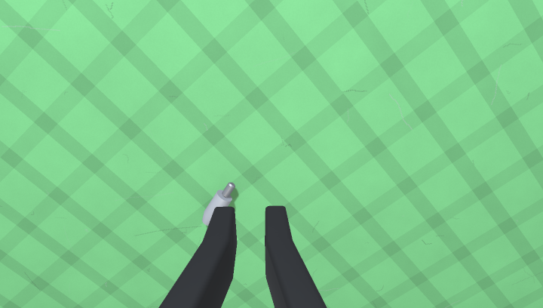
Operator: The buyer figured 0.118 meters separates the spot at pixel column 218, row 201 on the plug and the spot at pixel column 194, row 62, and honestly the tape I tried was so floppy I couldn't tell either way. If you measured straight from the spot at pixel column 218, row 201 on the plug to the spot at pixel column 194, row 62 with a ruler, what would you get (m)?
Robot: 0.094 meters.
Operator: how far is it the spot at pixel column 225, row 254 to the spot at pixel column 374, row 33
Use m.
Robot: 0.162 meters.
